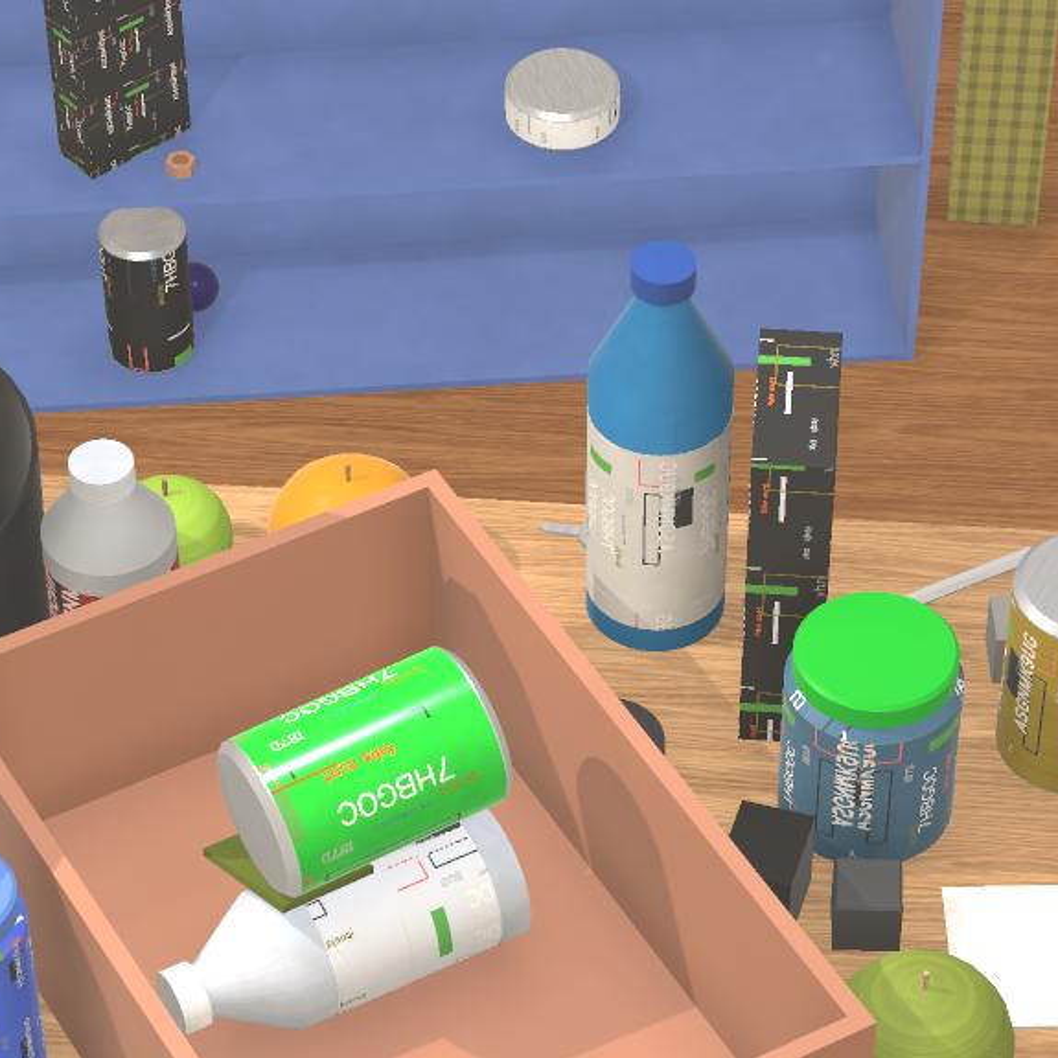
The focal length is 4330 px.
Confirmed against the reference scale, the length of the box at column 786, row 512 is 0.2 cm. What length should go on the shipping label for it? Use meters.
About 0.2 m, going by the photo. Is 0.2 cm a typo?
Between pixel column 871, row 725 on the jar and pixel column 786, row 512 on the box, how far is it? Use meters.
around 0.1 m
